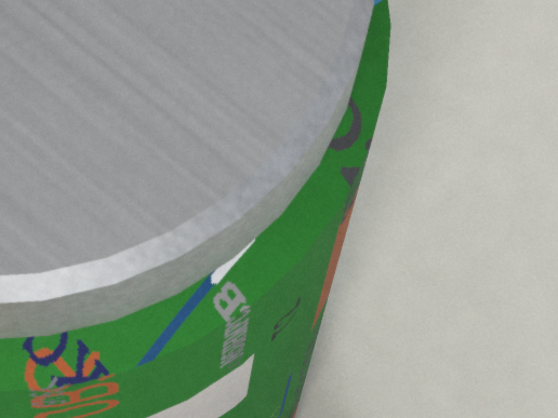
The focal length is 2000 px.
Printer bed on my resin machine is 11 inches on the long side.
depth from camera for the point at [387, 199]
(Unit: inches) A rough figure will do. 14 inches from the camera.
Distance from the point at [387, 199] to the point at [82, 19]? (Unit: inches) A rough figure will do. Just about 6 inches.
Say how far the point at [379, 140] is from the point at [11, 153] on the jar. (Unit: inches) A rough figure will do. Straight line: 7 inches.
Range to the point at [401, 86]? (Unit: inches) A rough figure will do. Roughly 14 inches from the viewpoint.
